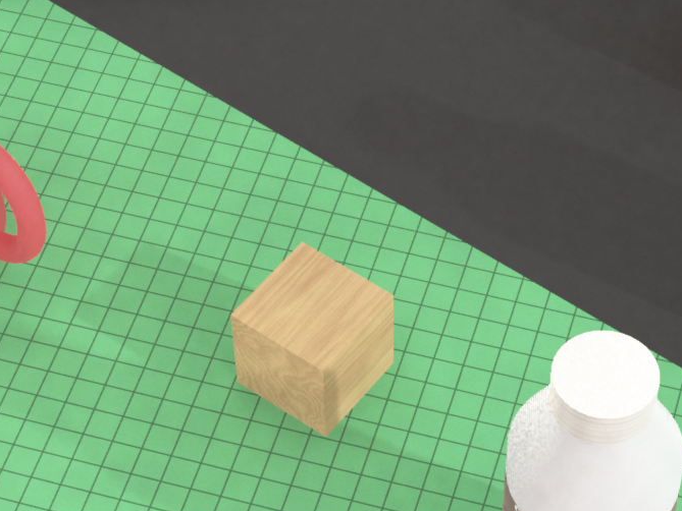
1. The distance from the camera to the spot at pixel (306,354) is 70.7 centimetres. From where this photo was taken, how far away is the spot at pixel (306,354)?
70.7 centimetres
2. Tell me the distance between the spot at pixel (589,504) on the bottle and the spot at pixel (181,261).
approximately 22 centimetres
